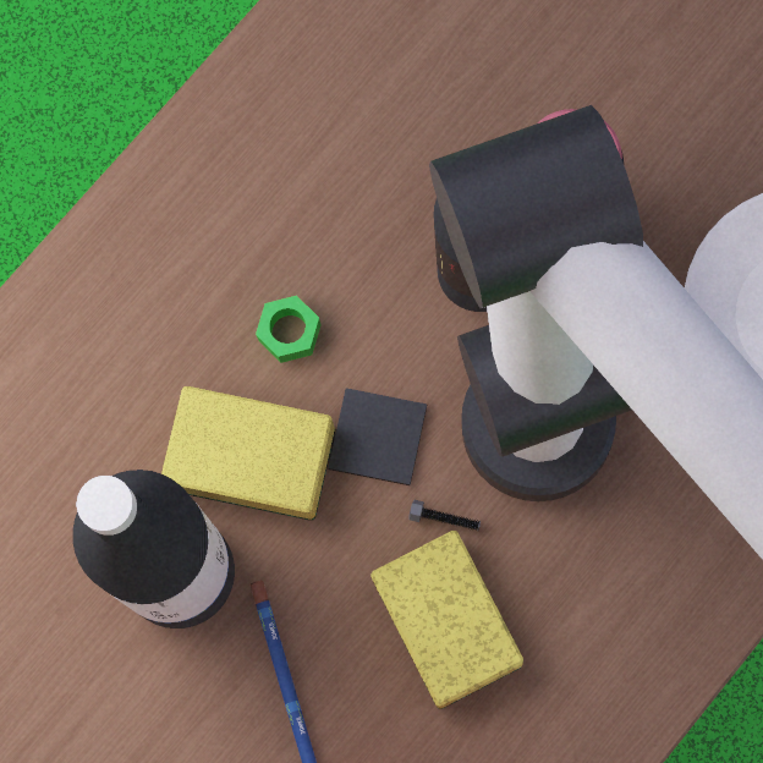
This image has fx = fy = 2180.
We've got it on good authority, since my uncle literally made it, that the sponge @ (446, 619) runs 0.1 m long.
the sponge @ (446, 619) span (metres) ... 0.1
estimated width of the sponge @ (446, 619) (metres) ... 0.06
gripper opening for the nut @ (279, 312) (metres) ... 0.04
